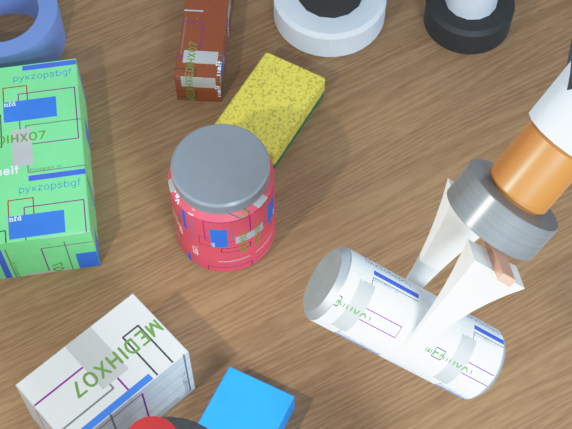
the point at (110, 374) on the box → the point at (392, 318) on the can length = 262 mm.
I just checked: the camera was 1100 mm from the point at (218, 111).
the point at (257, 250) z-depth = 997 mm.
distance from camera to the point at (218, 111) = 1100 mm.
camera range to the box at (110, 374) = 884 mm.
